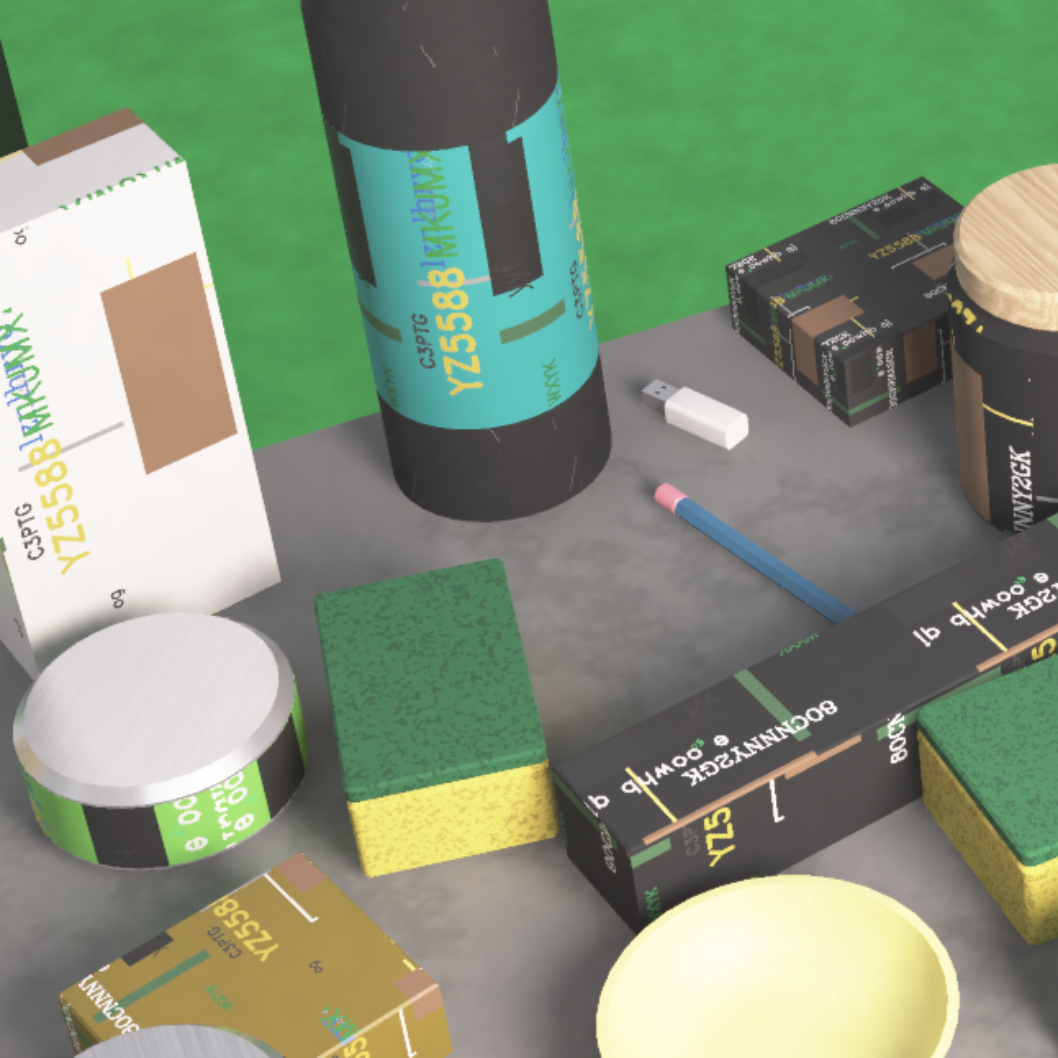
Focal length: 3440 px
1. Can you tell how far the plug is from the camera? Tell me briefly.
Around 1181 millimeters.
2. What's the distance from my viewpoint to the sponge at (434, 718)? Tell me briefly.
Close to 1026 millimeters.
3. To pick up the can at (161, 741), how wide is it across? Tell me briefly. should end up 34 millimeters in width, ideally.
Looks like 83 millimeters.
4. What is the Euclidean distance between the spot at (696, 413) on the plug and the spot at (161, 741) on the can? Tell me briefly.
Around 234 millimeters.
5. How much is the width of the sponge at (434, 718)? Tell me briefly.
About 59 millimeters.
